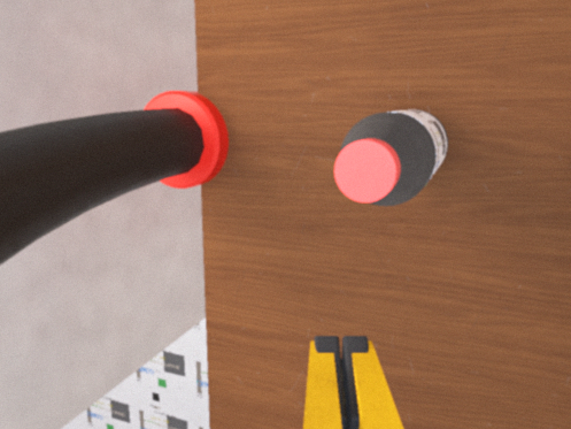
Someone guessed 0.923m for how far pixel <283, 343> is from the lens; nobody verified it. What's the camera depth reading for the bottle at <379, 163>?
~0.23m
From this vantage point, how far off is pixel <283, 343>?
~0.476m
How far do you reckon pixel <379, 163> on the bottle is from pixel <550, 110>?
~0.197m
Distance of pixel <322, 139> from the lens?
~0.419m
